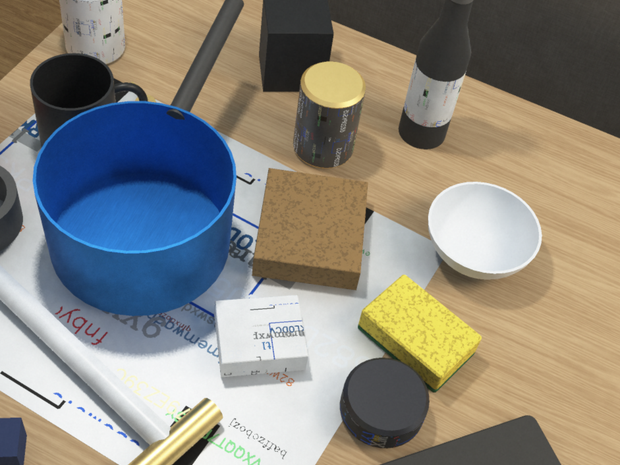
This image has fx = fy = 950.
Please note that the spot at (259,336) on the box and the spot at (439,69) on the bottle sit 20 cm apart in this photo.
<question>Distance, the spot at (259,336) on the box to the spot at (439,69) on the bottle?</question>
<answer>20 cm</answer>
